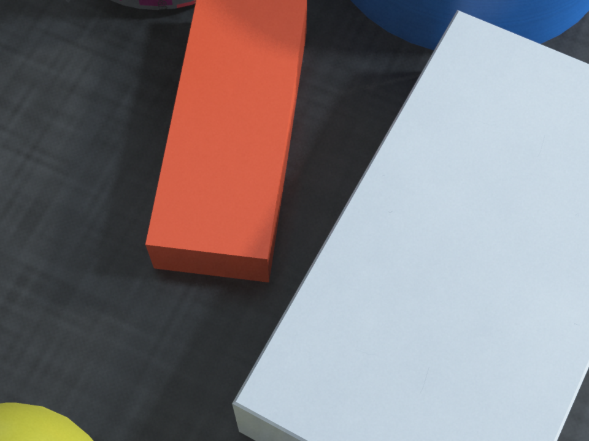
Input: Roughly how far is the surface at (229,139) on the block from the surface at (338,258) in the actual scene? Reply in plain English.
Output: Roughly 63 mm in a straight line.
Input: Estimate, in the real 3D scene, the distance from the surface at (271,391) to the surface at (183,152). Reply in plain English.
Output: Roughly 93 mm in a straight line.
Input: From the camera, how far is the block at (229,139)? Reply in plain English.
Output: I'd estimate 328 mm.
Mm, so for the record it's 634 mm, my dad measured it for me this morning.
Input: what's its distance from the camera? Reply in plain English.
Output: 634 mm.
